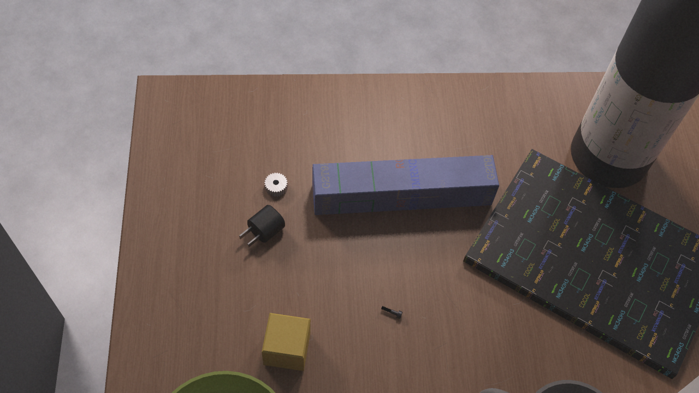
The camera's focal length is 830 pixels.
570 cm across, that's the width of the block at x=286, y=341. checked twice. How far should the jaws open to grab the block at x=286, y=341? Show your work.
570 cm can't be right, so I'll go by the picture.
Distance from the camera ≈ 75.9 cm
Endpoints: (264, 338), (308, 345)
Span in the image = √((308 − 264)² + (345 − 338)²) = 45 px
Physical span = distance from the camera × span in the image / focal length = 75.9 × 45 / 830 = 4.1 cm
